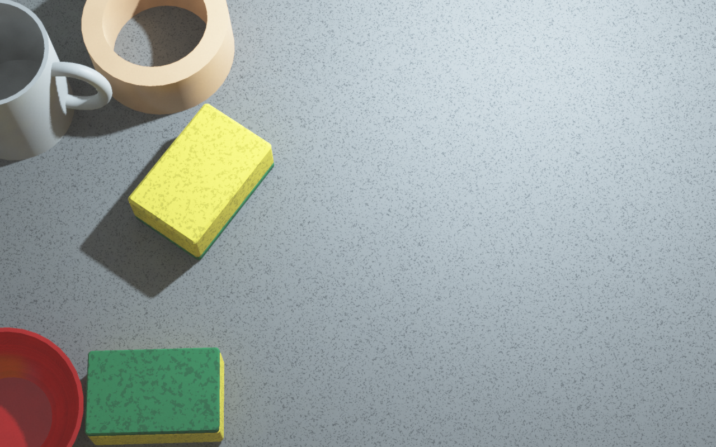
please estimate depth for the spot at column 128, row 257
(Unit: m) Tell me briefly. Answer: About 1.083 m.
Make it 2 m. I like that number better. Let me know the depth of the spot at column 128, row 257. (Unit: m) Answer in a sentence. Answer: I'd estimate 1.083 m.
